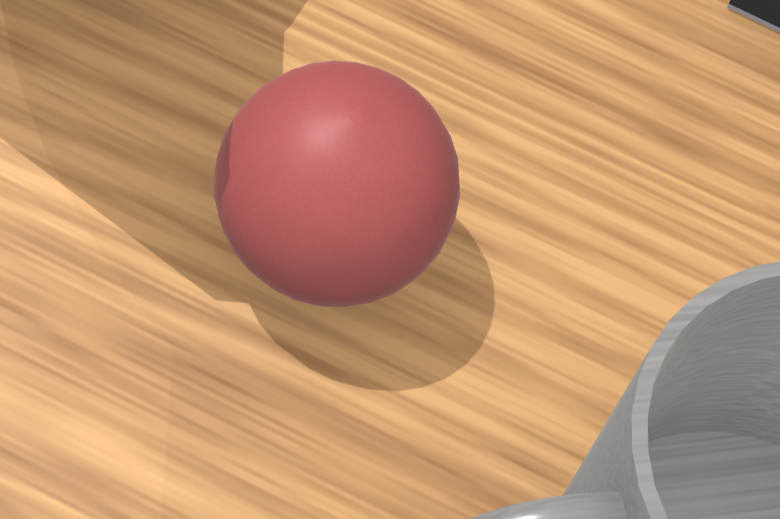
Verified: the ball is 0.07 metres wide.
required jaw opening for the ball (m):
0.07
